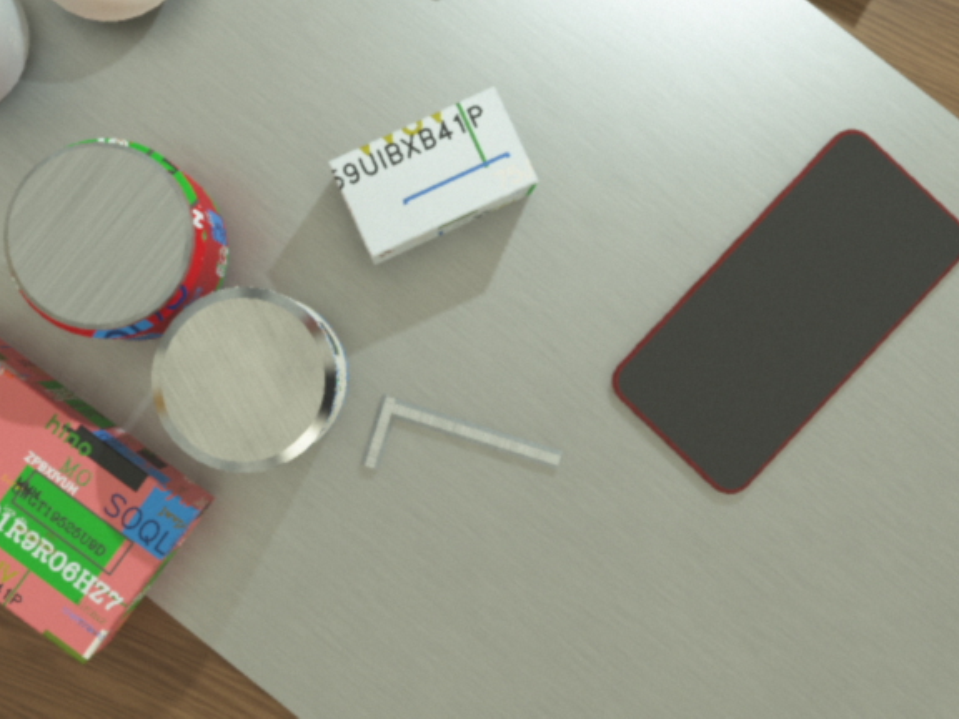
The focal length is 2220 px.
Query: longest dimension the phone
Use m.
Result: 0.148
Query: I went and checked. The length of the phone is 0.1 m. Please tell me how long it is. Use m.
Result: 0.1
